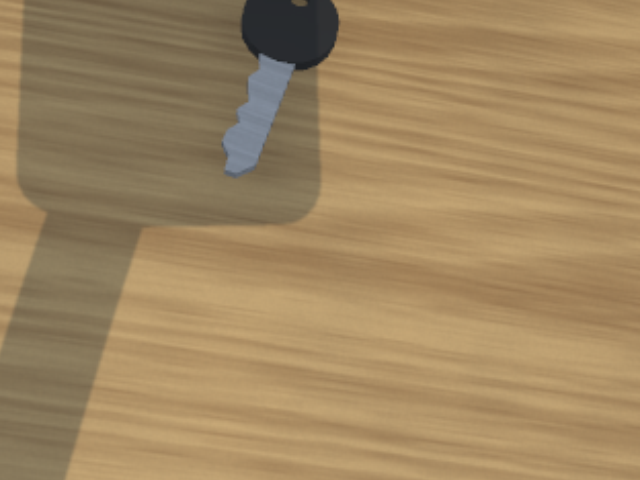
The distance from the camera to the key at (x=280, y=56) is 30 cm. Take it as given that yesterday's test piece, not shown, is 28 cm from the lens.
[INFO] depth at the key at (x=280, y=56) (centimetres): 30
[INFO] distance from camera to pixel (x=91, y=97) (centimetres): 29
